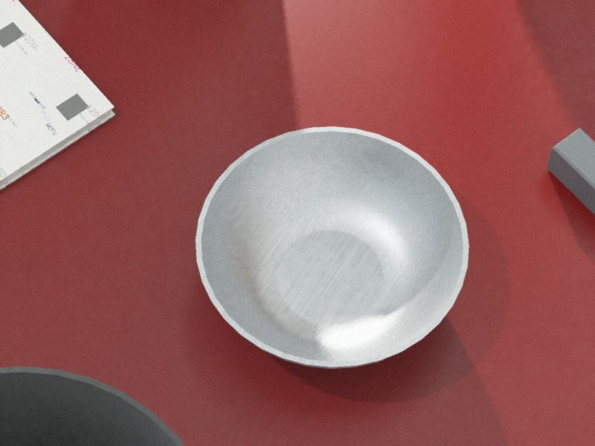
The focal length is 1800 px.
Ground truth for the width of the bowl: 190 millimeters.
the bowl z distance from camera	1312 millimeters
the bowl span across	190 millimeters
